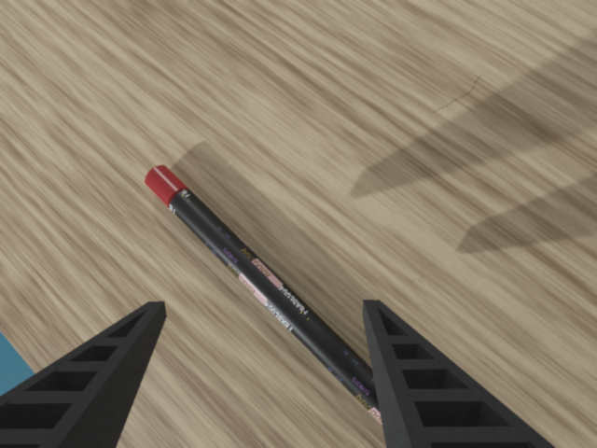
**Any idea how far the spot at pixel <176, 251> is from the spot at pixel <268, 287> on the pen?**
38mm

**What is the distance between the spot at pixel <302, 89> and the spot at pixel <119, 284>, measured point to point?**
~89mm

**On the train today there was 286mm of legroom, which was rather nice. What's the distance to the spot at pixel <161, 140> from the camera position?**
Maybe 145mm.

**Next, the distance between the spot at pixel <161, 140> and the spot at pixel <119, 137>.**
That's roughly 17mm.

